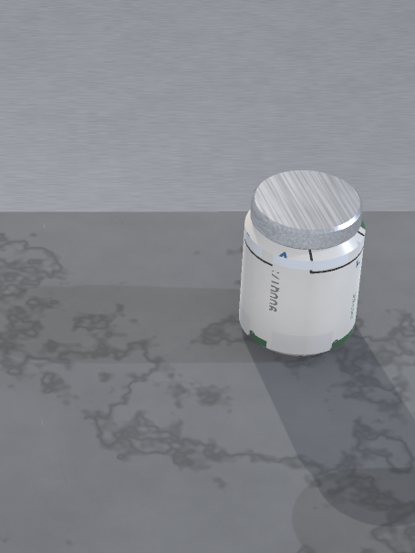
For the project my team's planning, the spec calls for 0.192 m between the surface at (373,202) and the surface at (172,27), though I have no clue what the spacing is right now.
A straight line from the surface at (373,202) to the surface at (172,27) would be 0.566 m long.
